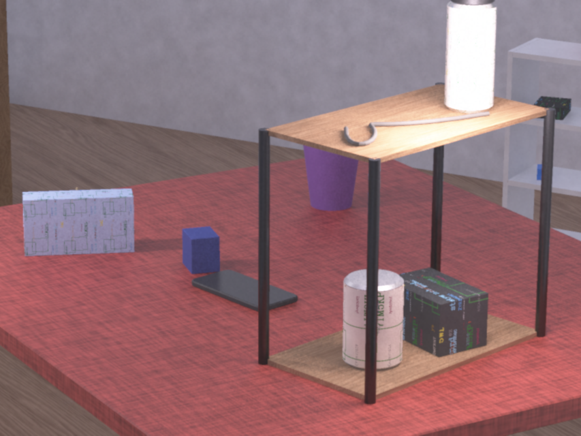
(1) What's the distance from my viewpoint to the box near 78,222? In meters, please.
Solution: 3.19 meters or so.
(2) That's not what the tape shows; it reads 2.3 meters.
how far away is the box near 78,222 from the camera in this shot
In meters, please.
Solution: No need to estimate: it's 2.3 meters.
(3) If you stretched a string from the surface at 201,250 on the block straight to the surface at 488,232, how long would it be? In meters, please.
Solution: It comes to 0.33 meters.
